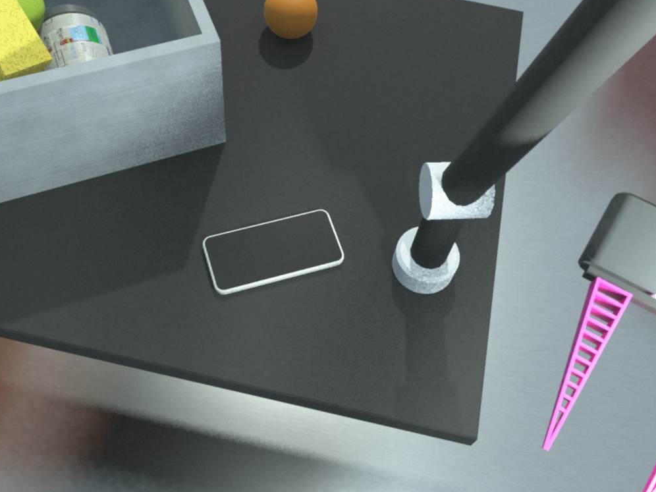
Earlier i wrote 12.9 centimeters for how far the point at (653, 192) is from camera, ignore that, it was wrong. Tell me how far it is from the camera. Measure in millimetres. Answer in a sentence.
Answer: The point at (653, 192) sits about 1824 millimeters away.
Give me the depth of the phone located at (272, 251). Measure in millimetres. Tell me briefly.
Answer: Maybe 828 millimeters.
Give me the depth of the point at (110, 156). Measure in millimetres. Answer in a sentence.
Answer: Its depth is about 842 millimeters.
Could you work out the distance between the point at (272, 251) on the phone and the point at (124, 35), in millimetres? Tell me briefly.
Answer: Straight line: 363 millimeters.
